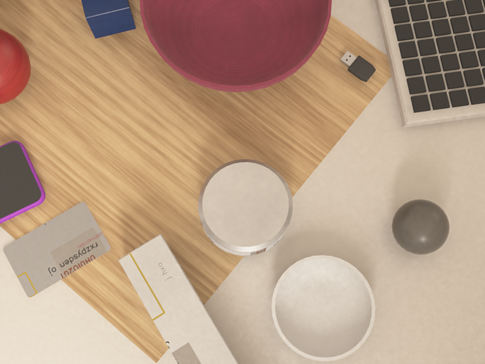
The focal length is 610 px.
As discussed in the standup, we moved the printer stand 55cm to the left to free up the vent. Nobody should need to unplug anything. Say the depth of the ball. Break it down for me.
Actual size ≈ 4.9 cm
Opposite edges: (392, 227), (449, 227)
Size in pixels = 449 - 392 = 57 px
Depth = focal length × actual size / size in pixels = 610 × 4.9 / 57 = 52.4 cm
